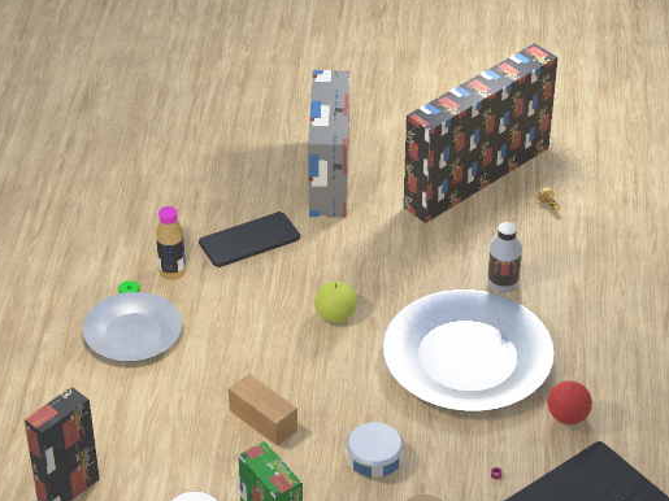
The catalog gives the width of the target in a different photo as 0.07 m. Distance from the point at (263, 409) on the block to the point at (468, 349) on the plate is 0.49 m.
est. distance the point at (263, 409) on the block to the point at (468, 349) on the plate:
0.49 m
